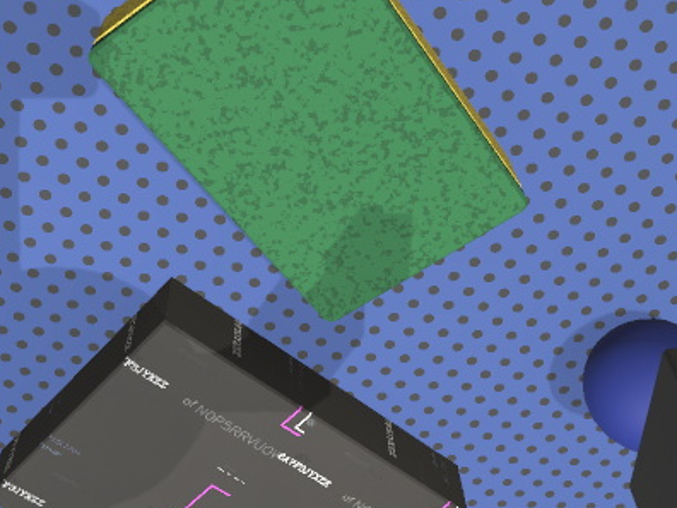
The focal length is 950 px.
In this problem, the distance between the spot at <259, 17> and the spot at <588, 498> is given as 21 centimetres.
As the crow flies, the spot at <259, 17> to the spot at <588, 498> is 21 centimetres.
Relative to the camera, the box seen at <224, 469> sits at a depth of 28 centimetres.
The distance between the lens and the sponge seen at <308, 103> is 21 centimetres.
